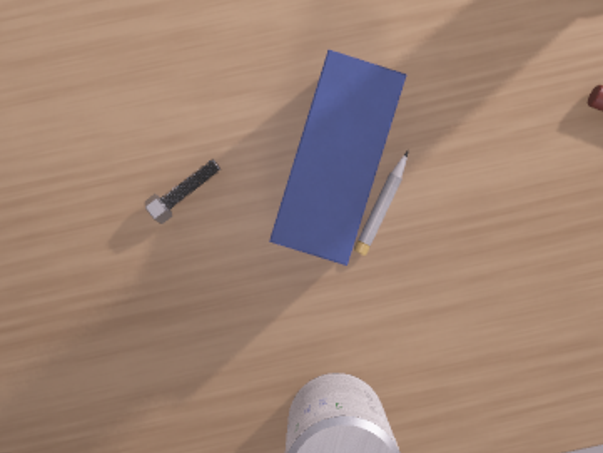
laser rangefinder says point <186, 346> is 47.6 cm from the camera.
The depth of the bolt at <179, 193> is 46 cm.
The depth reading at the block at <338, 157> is 40.3 cm.
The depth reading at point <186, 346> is 47.6 cm.
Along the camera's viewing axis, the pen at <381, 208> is 46.2 cm out.
